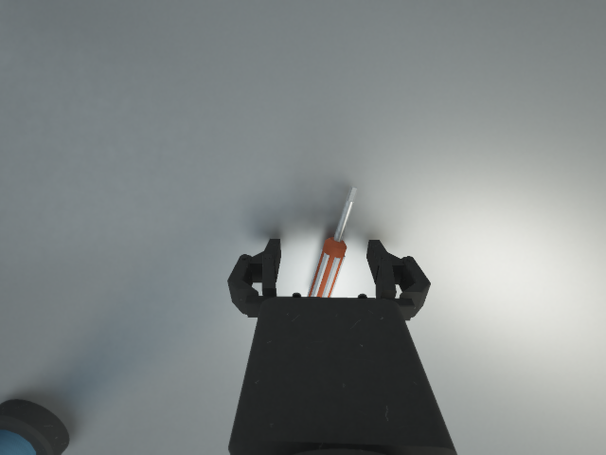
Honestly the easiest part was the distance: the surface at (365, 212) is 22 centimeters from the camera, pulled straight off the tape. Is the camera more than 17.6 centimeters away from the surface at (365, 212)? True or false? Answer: true
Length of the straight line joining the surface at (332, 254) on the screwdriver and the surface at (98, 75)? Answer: ~25 centimeters
